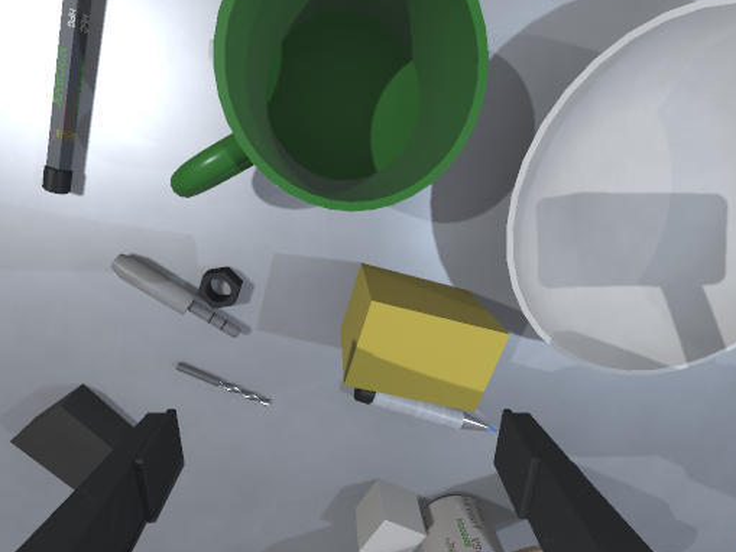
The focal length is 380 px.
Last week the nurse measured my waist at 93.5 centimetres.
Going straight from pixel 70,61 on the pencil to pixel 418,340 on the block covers 19.2 centimetres.
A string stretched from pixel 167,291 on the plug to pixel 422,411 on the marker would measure 16 centimetres.
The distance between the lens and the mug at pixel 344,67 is 17.7 centimetres.
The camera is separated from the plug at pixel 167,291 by 19.5 centimetres.
